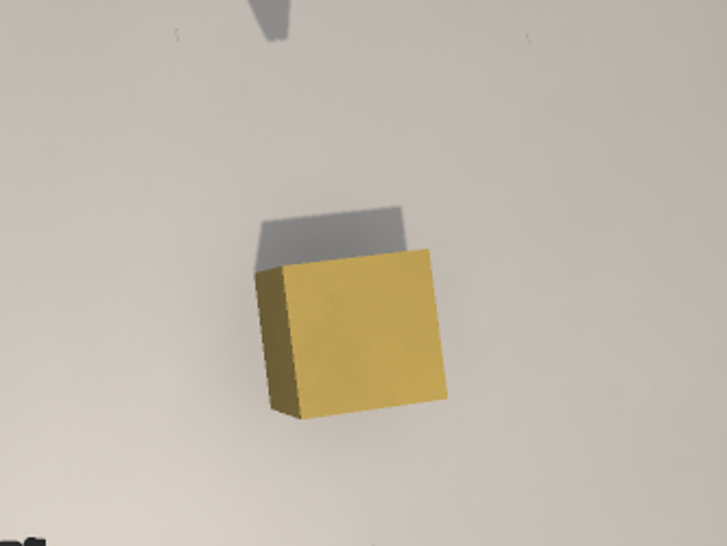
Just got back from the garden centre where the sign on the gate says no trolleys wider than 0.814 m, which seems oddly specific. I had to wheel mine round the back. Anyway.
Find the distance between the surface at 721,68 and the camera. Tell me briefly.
Somewhere near 0.497 m.
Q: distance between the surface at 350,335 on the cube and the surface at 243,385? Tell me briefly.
Estimated: 0.062 m.
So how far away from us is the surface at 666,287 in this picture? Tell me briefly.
0.486 m from the camera.
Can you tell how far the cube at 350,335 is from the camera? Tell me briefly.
Its depth is about 0.394 m.
